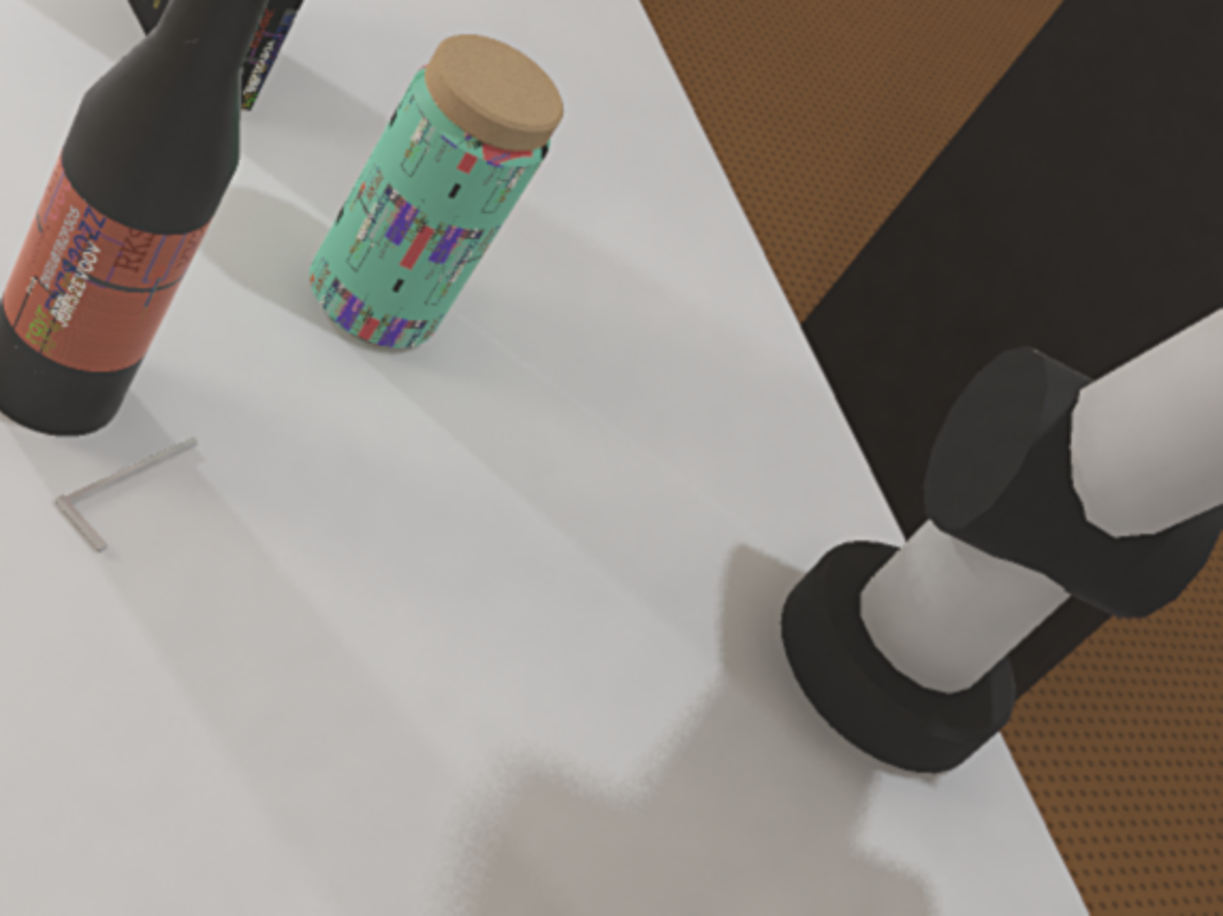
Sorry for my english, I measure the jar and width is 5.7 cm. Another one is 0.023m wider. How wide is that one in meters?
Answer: 0.08m
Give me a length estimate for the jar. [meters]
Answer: about 0.131m
